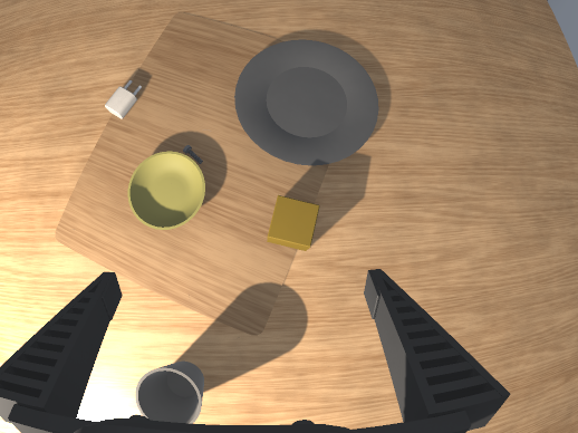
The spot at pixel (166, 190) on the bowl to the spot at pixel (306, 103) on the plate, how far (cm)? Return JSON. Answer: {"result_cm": 21.4}
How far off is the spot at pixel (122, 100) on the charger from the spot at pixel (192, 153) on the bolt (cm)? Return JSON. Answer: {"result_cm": 12.5}
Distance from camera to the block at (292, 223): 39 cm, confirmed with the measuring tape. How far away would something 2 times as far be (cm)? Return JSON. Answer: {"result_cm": 78}
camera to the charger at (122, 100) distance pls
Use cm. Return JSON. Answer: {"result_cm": 43}
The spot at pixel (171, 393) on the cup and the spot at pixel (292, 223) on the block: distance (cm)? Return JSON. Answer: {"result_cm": 24.9}
